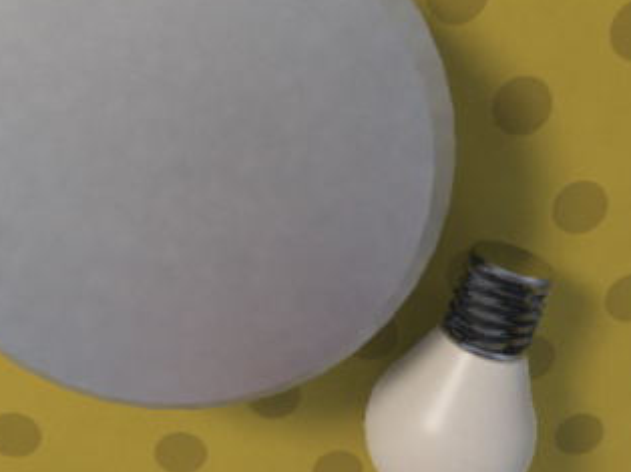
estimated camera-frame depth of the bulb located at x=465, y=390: 147 mm
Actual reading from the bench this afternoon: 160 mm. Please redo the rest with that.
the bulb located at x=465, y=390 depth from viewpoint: 160 mm
